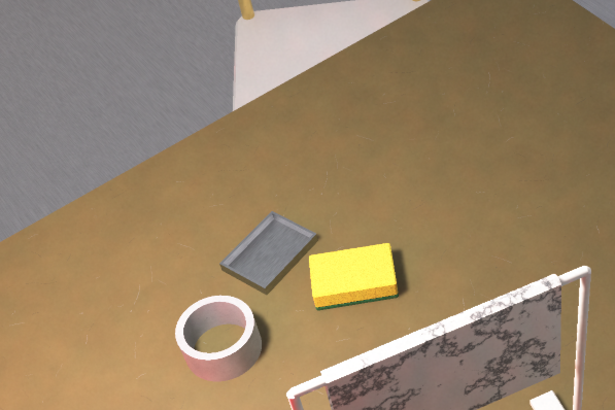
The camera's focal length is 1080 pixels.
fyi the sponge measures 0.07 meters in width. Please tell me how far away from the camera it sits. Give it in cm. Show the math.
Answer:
True size: about 7.0 cm (from the question)
Opposite edges: (348, 250), (356, 303)
Size in pixels = sqrt((356 - 348)^2 + (303 - 250)^2) = 54 px
Distance from the camera = focal length * true size / size in pixels = 1080 * 7.0 / 54 = 140.0 cm
